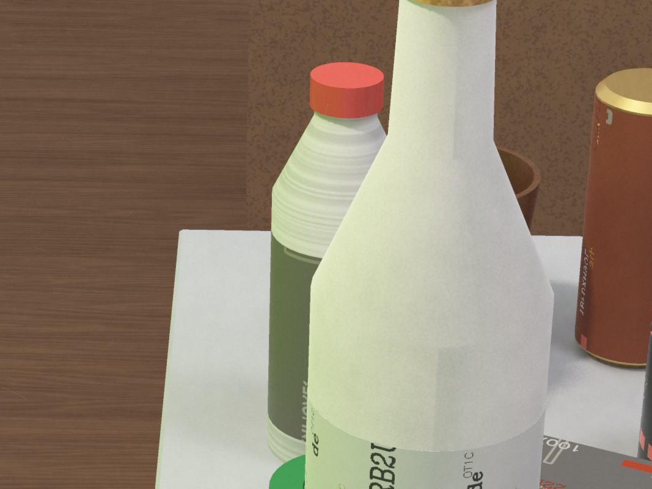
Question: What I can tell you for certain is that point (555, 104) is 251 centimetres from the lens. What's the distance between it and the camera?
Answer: 251 centimetres

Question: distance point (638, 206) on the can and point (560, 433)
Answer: 11 centimetres

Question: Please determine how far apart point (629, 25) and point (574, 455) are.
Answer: 170 centimetres

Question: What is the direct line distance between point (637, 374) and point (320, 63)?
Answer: 147 centimetres

